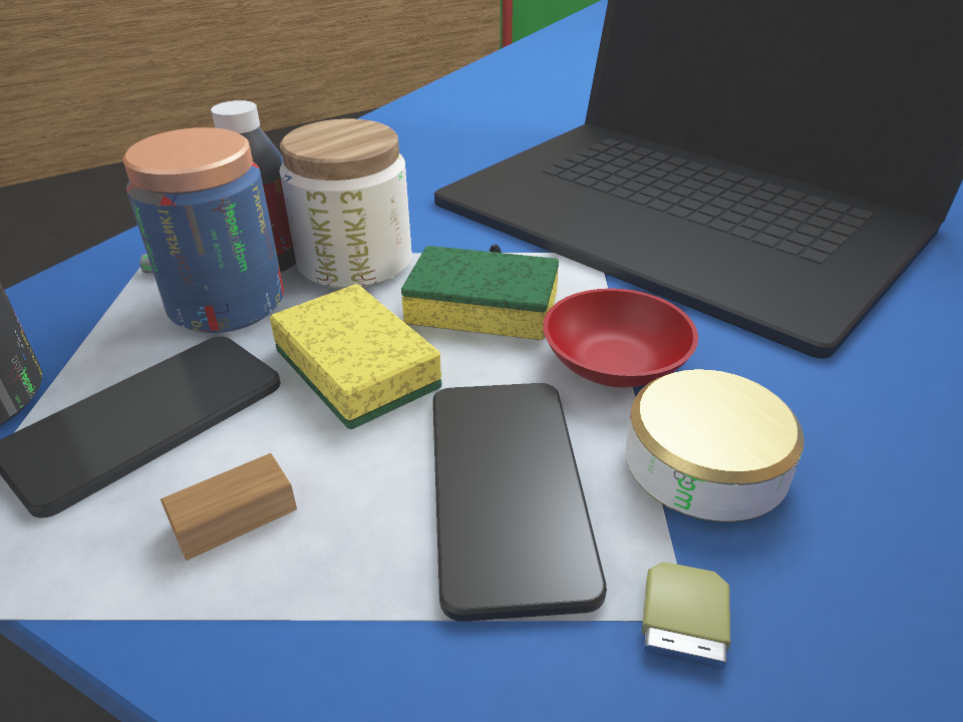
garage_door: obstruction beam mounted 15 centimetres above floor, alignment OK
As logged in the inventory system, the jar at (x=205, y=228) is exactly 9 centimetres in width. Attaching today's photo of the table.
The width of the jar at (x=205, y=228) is 9 centimetres.
